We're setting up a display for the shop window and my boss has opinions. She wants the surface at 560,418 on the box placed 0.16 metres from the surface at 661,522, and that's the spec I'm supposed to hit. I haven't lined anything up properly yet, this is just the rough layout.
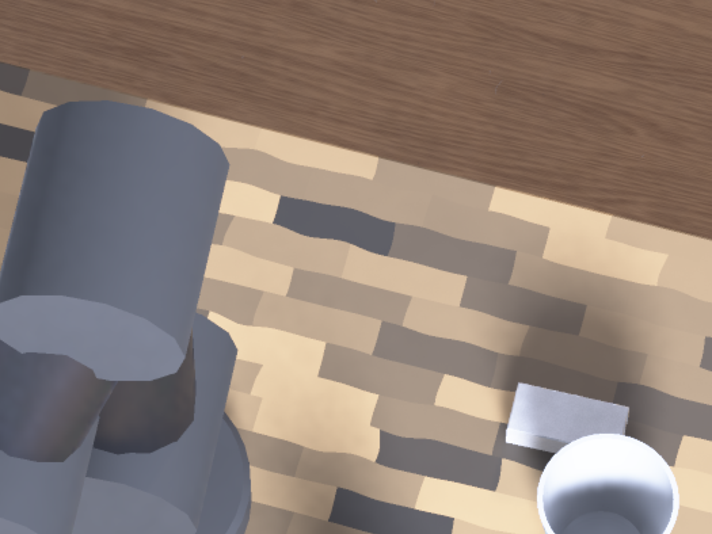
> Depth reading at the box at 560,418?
2.97 metres
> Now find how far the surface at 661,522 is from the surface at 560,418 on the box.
0.1 metres
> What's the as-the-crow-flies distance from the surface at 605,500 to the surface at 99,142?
0.48 metres
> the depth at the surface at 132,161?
2.61 metres
